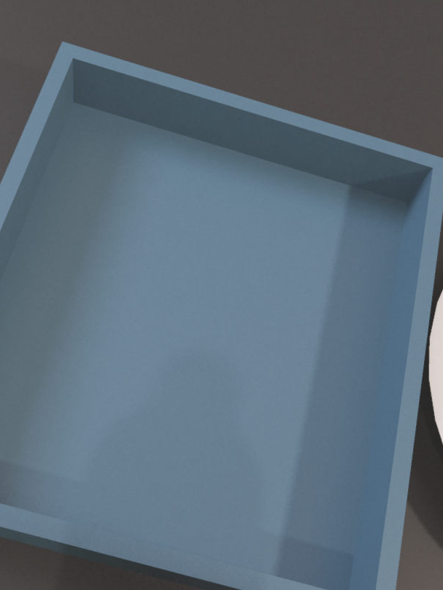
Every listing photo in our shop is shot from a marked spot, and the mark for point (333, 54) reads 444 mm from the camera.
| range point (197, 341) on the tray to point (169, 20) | 195 mm. |
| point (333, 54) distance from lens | 444 mm. |
